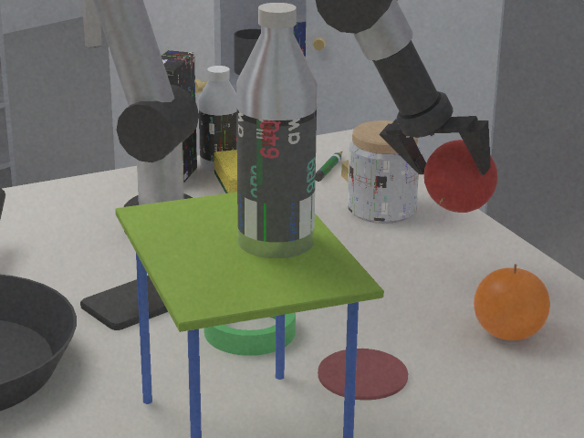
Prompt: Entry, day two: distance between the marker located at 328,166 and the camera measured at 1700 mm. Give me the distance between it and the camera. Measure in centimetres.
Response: Based on your figure, 170 centimetres.

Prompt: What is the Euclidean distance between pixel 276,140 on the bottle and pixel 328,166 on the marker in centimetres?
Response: Straight line: 71.5 centimetres.

